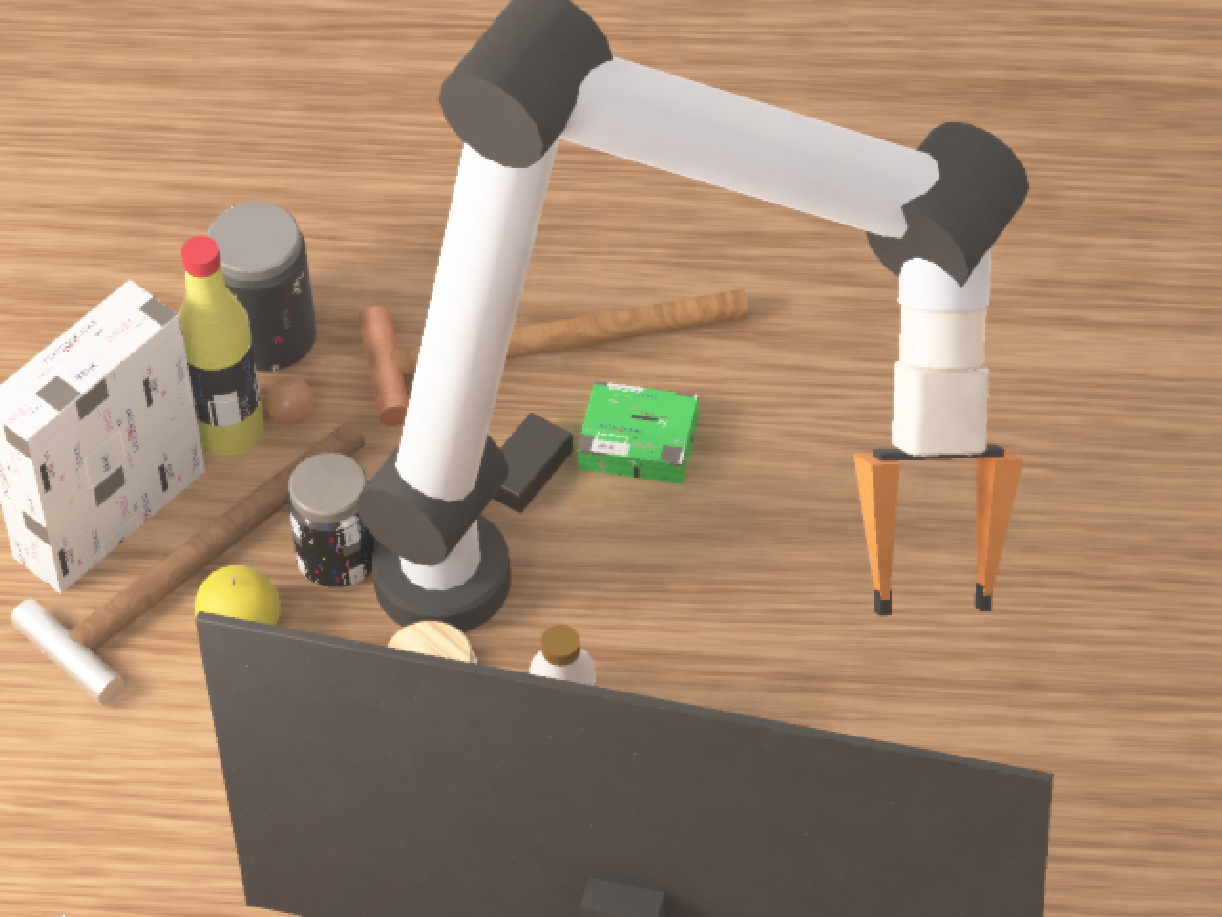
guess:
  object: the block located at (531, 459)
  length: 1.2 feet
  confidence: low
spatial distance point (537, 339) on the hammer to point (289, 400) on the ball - 0.7 feet
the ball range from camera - 12.8 feet
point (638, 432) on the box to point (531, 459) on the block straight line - 0.3 feet
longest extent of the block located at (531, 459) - 0.3 feet
